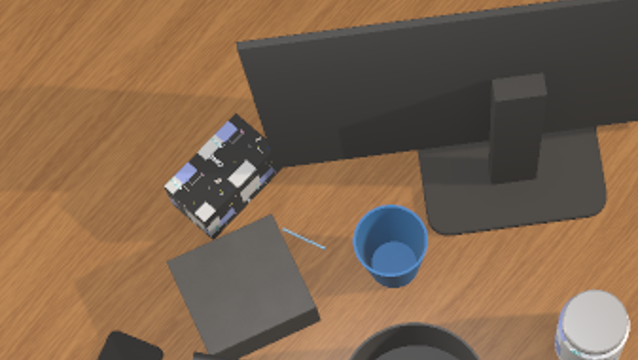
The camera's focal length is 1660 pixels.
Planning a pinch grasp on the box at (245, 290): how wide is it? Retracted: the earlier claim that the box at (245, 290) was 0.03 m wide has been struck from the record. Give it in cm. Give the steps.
Depth ≈ 191.9 cm
Endpoints: (192, 314), (295, 267)
Size in the image = √((295 − 192)² + (314 − 267)²) = 113 px
Real size = depth × size in the image / focal length = 191.9 × 113 / 1660 = 13.1 cm
